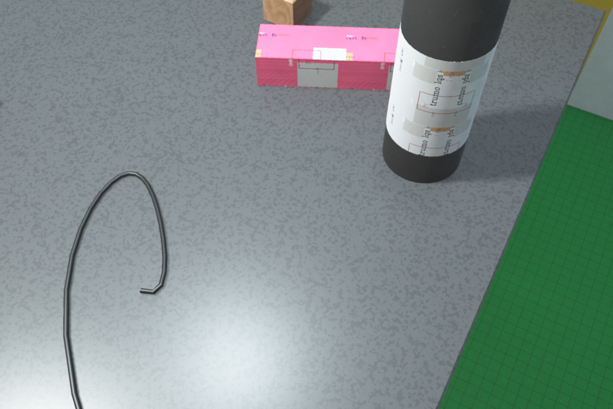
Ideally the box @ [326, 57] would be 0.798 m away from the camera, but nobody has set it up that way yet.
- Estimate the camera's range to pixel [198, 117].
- 0.635 m
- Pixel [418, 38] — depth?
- 0.46 m
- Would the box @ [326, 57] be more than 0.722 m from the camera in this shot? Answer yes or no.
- no
